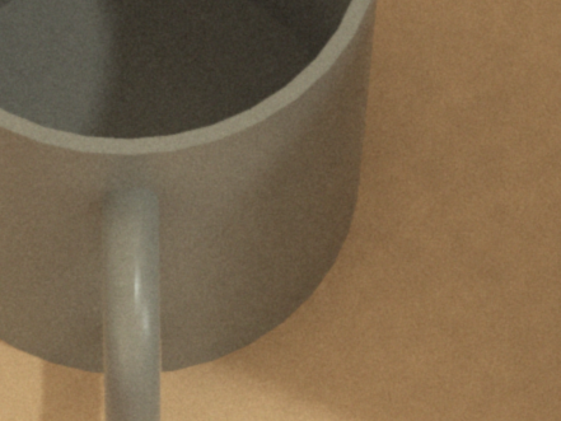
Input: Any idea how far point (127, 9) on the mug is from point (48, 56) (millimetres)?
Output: 19 mm
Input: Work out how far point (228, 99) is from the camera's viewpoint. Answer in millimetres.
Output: 789 mm
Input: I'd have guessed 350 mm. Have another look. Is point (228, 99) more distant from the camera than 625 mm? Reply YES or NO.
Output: YES
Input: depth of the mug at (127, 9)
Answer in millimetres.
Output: 798 mm
